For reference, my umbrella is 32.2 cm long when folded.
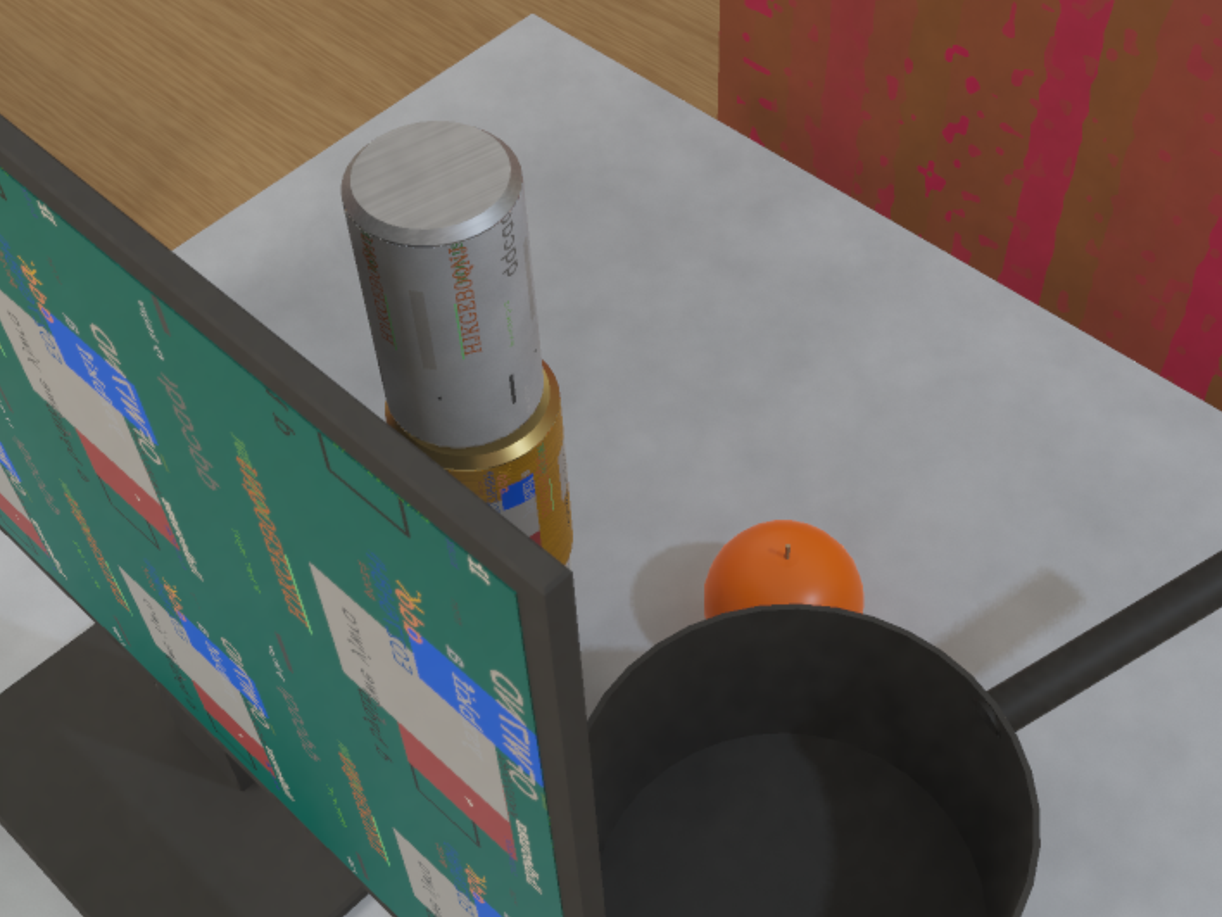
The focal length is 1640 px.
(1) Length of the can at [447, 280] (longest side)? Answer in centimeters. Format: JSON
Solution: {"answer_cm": 13}
